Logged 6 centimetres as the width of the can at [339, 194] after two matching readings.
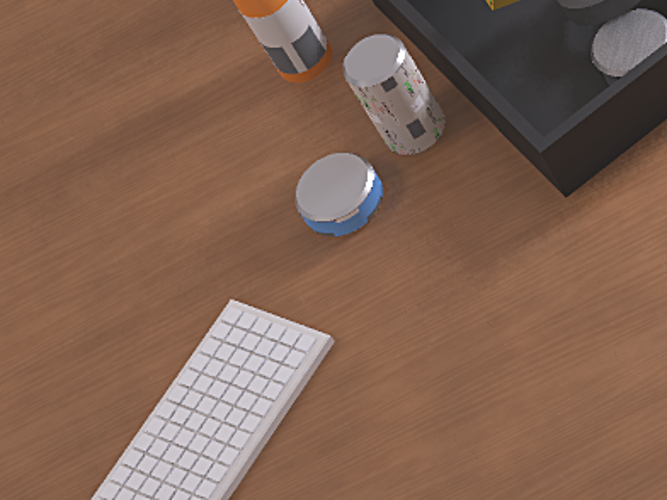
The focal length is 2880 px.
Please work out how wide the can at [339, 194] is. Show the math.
True size ≈ 6.0 cm (your figure)
There's nothing to calculate: the width is 6.0 cm.
